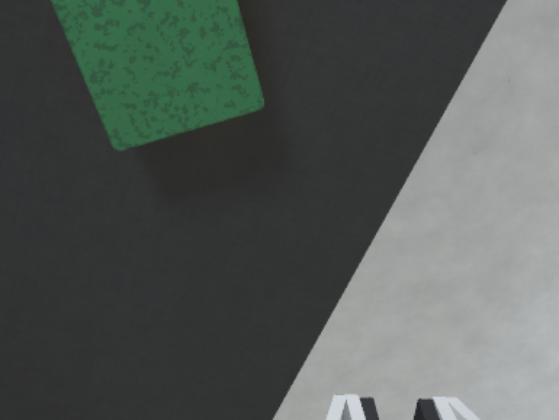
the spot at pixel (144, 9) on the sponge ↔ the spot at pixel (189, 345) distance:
218 millimeters
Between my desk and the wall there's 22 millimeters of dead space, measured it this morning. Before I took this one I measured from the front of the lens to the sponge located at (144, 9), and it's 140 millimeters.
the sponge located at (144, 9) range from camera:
140 millimeters
